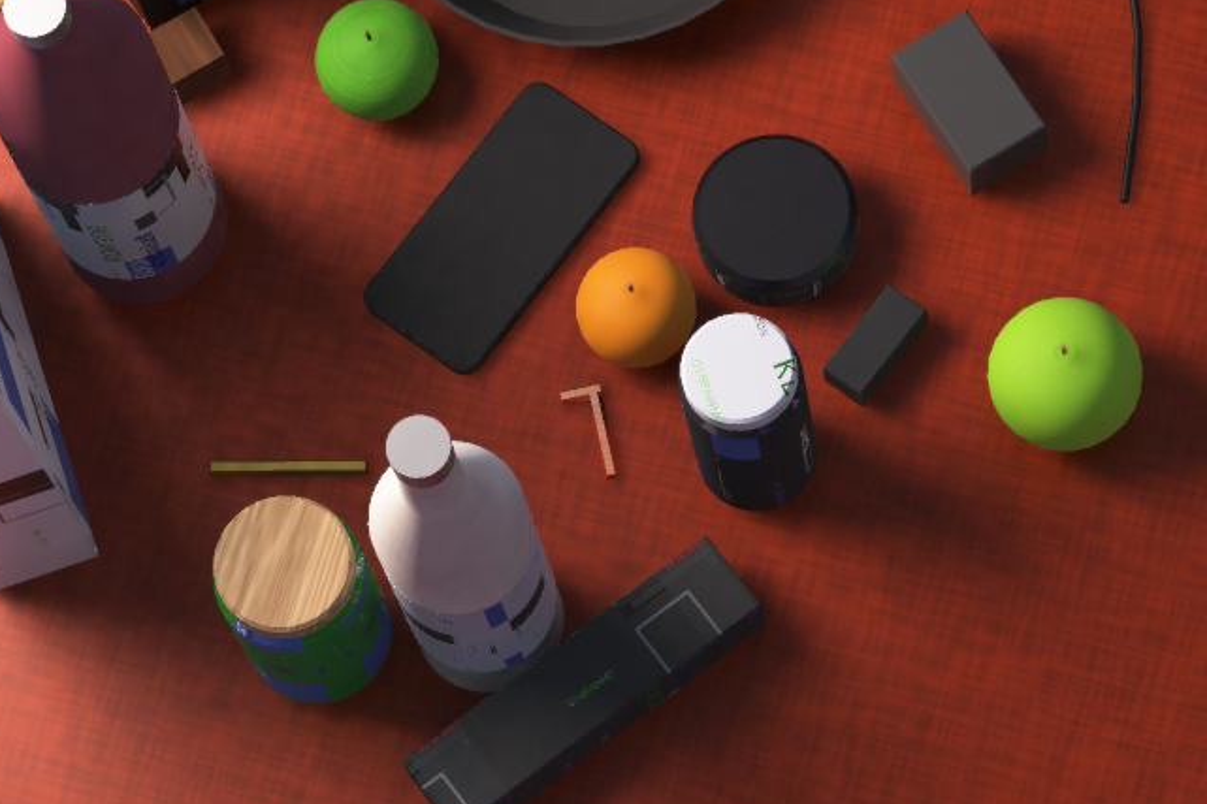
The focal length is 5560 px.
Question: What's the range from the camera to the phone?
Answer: 9.5 feet

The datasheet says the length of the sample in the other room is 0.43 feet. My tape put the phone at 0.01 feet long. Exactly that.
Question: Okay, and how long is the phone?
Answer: It looks closer to 0.5 feet, so I'd double-check that 0.01 feet.

